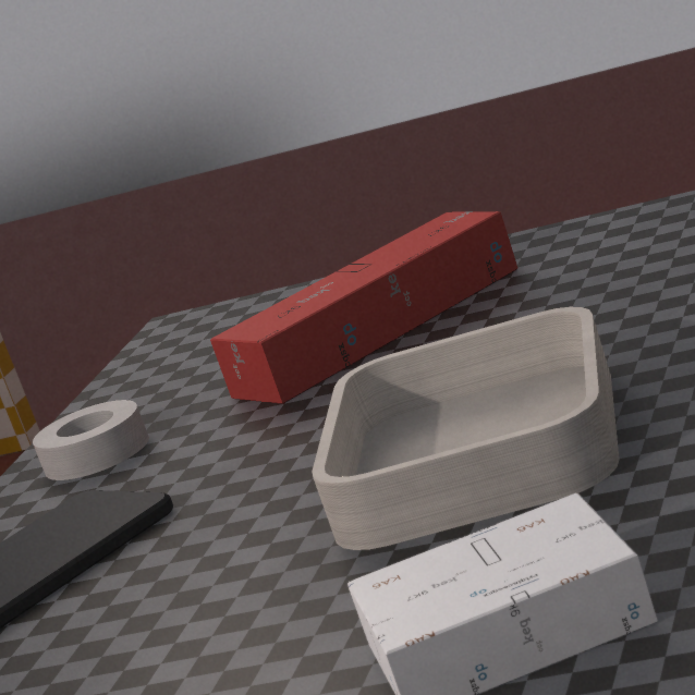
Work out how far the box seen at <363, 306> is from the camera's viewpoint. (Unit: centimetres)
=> Approximately 115.3 centimetres.
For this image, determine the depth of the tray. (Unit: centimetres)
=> Approximately 101.7 centimetres.
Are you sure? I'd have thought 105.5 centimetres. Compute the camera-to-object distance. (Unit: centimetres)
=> Approximately 101.7 centimetres.
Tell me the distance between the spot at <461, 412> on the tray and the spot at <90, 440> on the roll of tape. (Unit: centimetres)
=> Approximately 21.4 centimetres.
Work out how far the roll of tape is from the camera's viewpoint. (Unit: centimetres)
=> Approximately 110.2 centimetres.
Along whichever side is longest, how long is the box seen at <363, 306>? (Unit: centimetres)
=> Approximately 18.8 centimetres.
